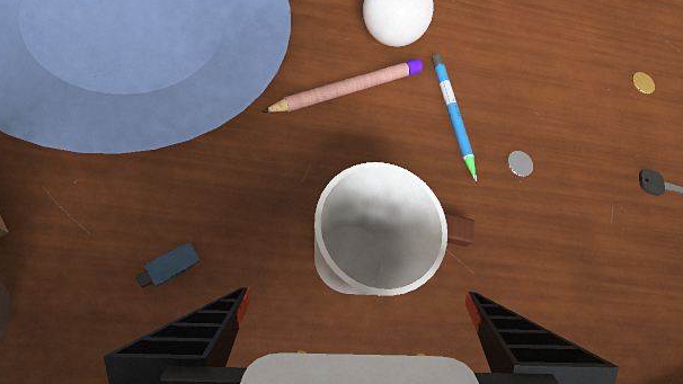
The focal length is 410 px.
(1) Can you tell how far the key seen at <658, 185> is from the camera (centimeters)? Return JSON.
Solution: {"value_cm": 35.6}
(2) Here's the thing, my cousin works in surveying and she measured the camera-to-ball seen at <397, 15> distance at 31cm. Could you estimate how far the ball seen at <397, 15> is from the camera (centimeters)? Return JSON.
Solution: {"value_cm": 31}
